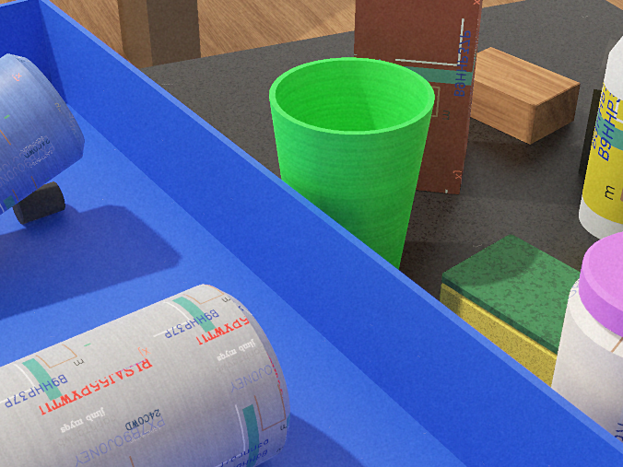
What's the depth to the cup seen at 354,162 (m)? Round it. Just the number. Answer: 0.49
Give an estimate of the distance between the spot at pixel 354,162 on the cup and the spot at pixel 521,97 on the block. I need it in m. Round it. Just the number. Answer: 0.23
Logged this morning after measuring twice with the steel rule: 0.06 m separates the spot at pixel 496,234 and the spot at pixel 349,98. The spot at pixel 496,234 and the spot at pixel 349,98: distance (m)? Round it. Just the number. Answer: 0.06
